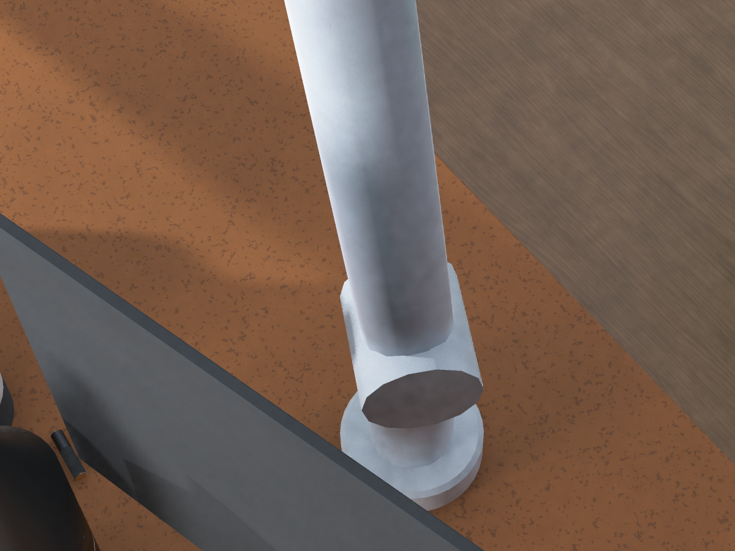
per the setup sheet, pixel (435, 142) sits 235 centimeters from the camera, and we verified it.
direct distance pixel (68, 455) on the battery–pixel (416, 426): 30 centimeters
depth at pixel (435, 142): 235 centimeters
